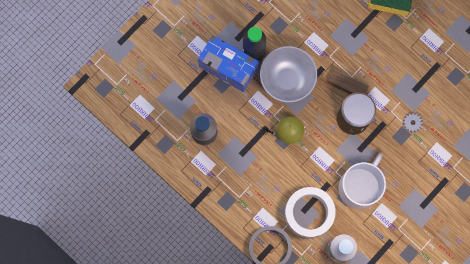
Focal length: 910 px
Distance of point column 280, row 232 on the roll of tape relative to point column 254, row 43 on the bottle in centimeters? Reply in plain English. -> Measured in 3D, the distance from point column 254, row 43 on the bottle to point column 280, row 232 on the roll of tape is 41 cm.
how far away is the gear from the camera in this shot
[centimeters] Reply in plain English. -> Measured from the camera, the gear is 202 cm away.
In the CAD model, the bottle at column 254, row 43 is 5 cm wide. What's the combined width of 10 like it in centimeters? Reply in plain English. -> That would be 50 cm.
